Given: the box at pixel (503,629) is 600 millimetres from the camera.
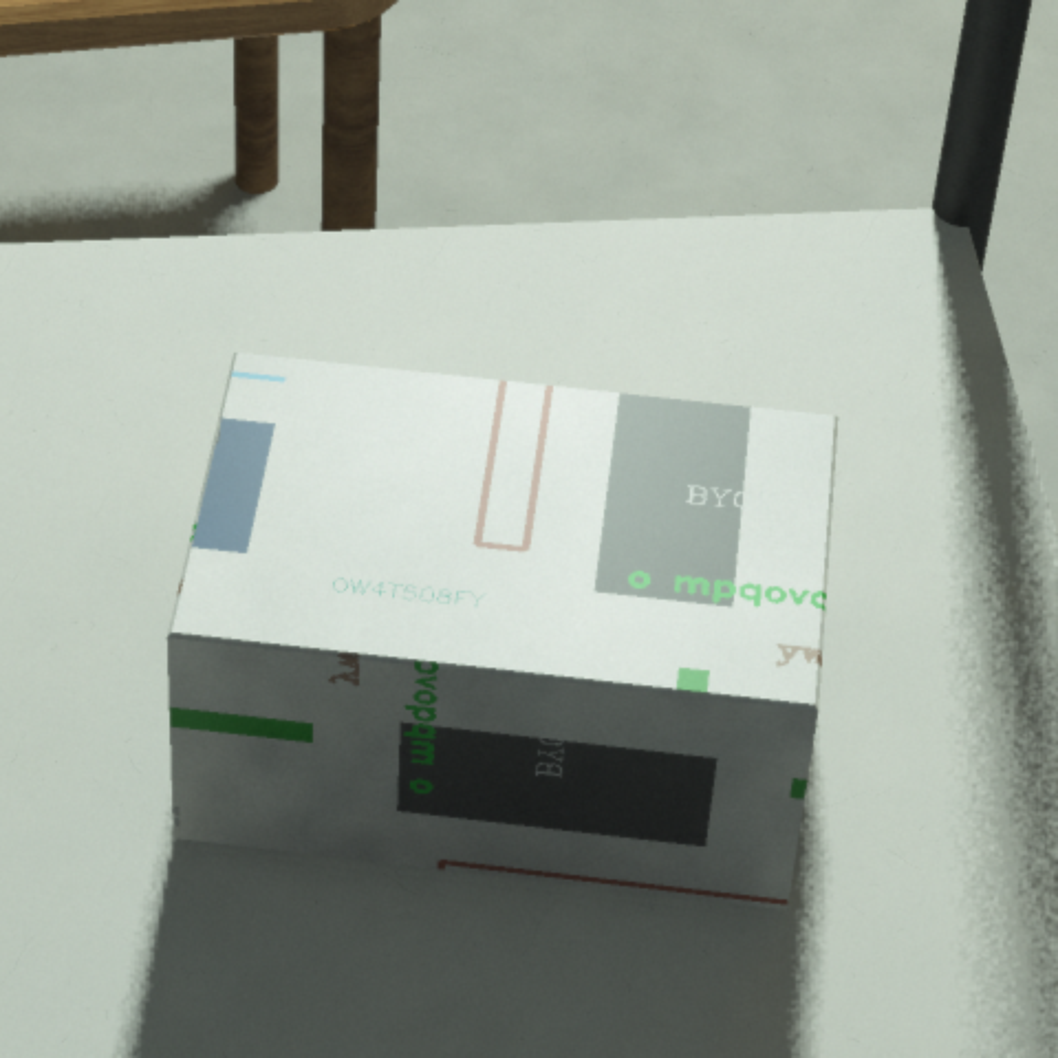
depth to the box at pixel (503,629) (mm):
600
